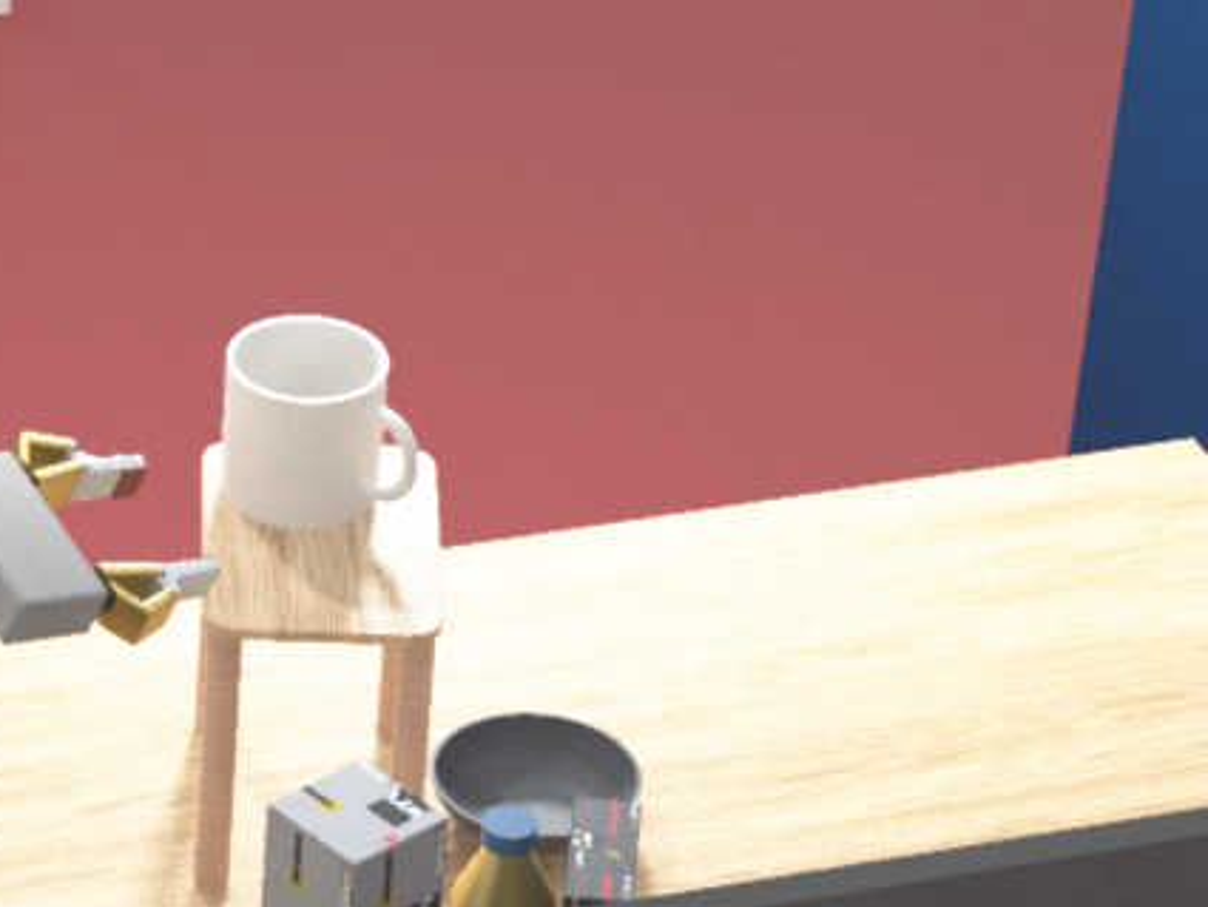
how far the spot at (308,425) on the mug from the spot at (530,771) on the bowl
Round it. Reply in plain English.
Approximately 1 ft.
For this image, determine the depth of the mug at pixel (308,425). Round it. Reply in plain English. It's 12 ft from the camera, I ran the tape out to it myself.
12 ft.
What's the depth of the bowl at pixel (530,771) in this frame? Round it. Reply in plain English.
That's 13 ft.
